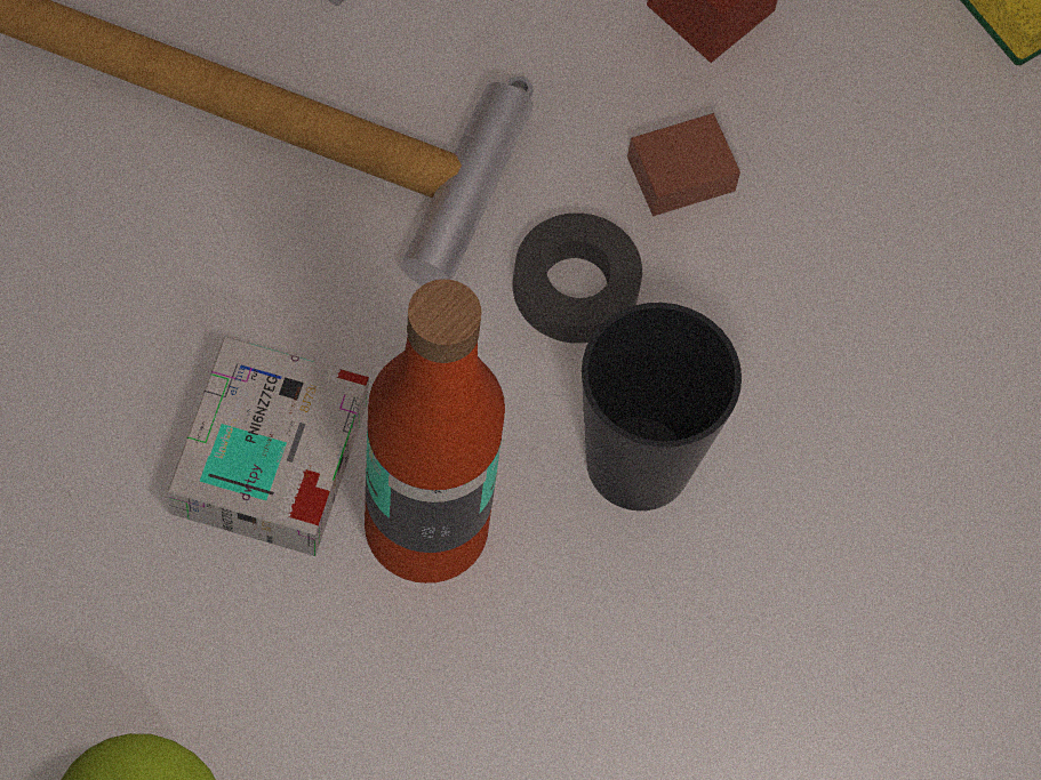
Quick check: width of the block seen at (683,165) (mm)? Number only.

48

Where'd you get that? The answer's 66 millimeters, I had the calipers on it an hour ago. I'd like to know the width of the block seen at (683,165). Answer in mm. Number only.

66

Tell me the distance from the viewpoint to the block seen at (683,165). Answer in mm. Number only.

1915

